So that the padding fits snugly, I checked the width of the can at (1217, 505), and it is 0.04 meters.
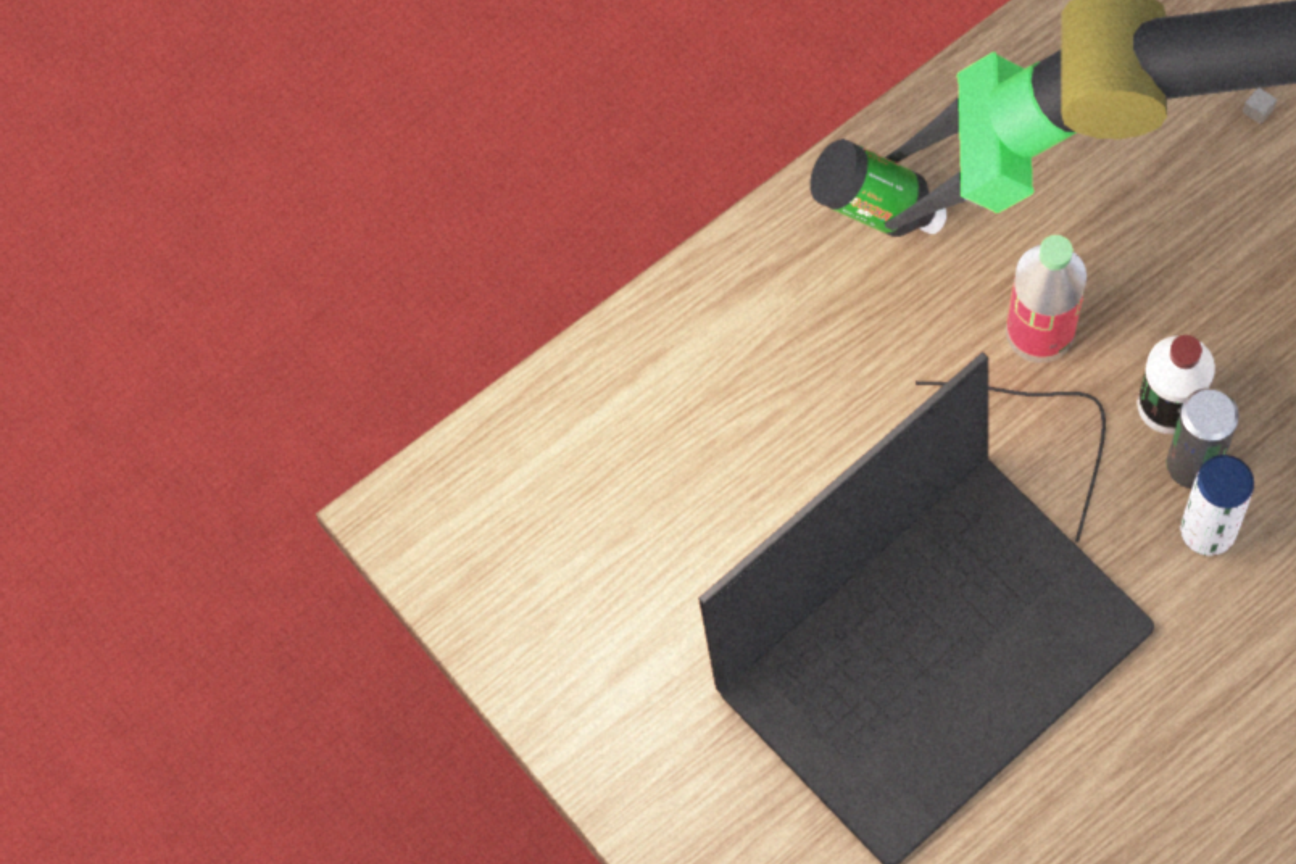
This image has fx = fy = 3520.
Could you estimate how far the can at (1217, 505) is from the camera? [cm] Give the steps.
Physical size ≈ 4.0 cm (given)
Edges: (1189, 494), (1244, 515)
Size in pixels = √((1244 - 1189)² + (515 - 494)²) = 59 px
Depth = focal length × physical size / size in pixels = 3520 × 4.0 / 59 = 238.6 cm
